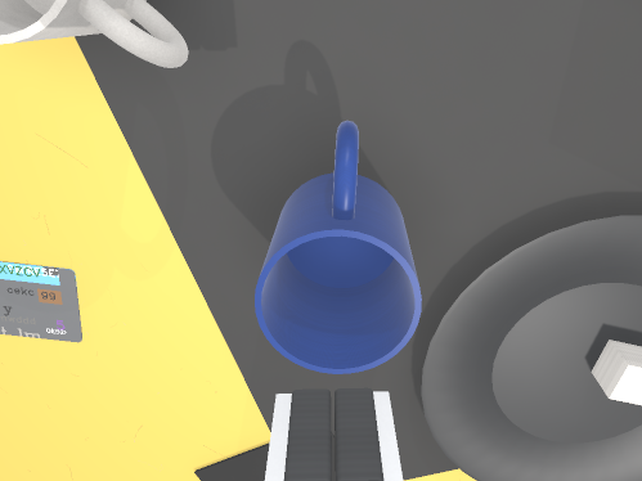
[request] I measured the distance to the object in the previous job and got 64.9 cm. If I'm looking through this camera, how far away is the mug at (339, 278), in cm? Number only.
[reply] 31.6
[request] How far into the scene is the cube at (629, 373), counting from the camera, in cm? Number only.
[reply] 30.2
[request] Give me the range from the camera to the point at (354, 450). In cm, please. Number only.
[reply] 12.1
